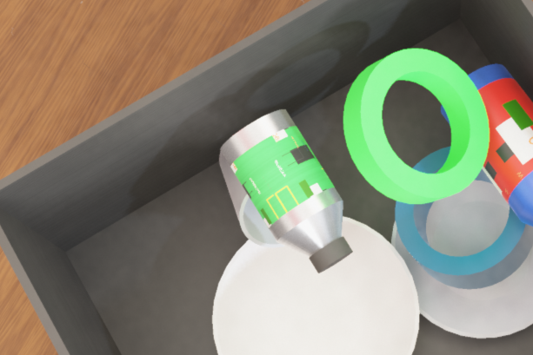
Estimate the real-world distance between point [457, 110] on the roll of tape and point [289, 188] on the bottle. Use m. 0.137 m
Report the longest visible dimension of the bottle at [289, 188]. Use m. 0.118 m
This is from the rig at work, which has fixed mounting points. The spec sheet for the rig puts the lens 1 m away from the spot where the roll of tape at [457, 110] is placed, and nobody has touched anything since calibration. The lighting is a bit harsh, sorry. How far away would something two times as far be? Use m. 2 m
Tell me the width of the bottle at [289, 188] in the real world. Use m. 0.053 m
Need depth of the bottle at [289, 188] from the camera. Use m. 0.967 m
